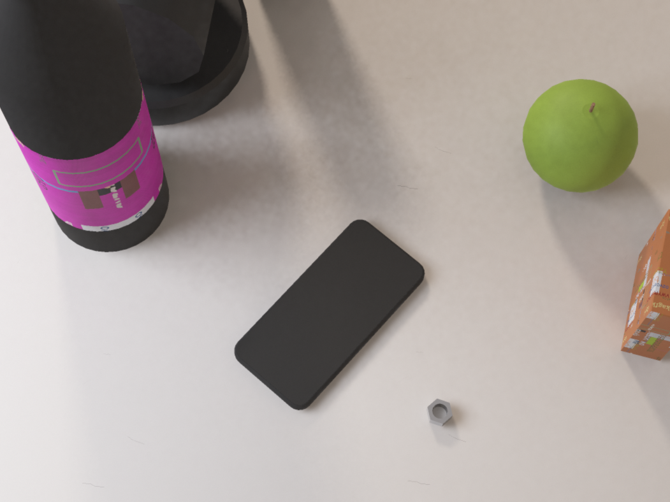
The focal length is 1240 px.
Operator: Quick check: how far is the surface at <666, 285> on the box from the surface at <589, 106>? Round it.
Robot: Straight line: 0.14 m.
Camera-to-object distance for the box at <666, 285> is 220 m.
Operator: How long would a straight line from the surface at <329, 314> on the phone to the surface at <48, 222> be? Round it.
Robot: ~0.22 m
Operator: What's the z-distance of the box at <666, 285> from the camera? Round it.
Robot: Roughly 0.82 m. The 220 m figure must have the wrong number or unit.
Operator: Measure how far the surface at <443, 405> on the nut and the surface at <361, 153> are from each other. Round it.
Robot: My estimate is 0.21 m.
